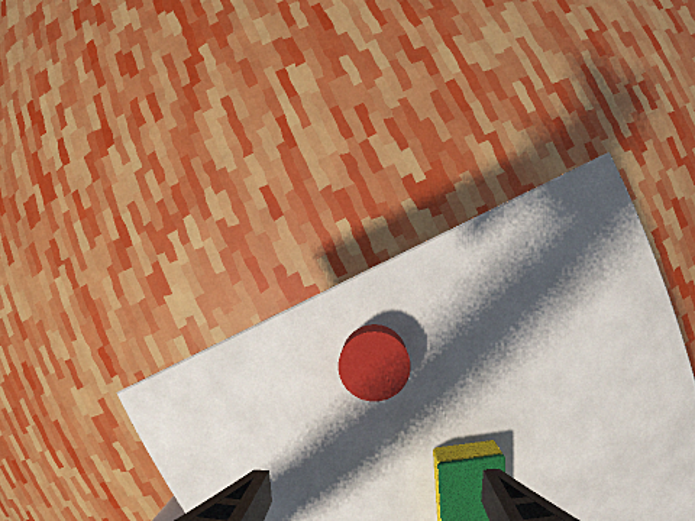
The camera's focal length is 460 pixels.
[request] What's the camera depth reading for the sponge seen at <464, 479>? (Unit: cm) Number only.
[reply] 34.7
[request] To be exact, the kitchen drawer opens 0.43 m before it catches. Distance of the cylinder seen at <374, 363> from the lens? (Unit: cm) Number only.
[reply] 34.9
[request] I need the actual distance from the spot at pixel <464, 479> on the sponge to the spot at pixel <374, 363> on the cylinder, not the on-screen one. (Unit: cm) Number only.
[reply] 12.8
